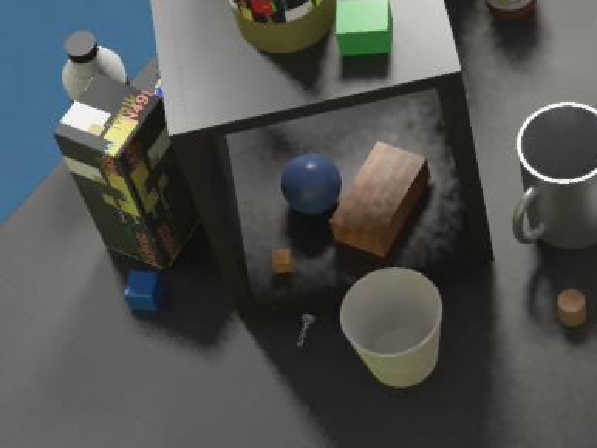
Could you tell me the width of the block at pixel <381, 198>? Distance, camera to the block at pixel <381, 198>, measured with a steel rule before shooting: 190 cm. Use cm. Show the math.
Depth = 190.0 cm (from the question)
Endpoints: (353, 182), (408, 214)
Size in pixels = √((408 − 353)² + (214 − 182)²) = 64 px
Focal length ≈ 2000 px
Physical size = depth × size in pixels / focal length = 190.0 × 64 / 2000 = 6.1 cm
